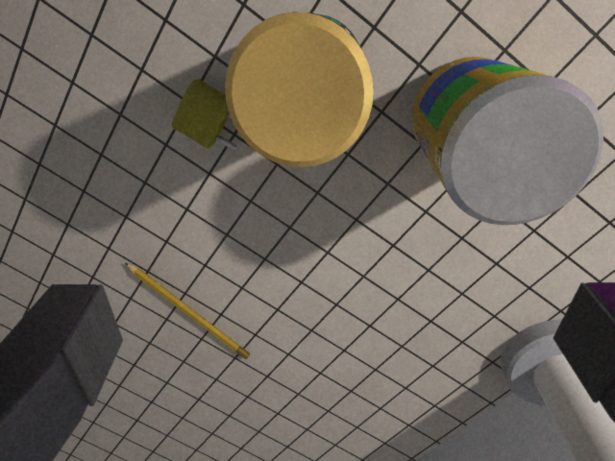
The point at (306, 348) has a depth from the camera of 16 in.
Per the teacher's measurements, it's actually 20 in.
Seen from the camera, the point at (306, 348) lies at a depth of 20 in.
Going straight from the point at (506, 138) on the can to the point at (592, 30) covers 7 in.
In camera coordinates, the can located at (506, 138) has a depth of 9.5 in.
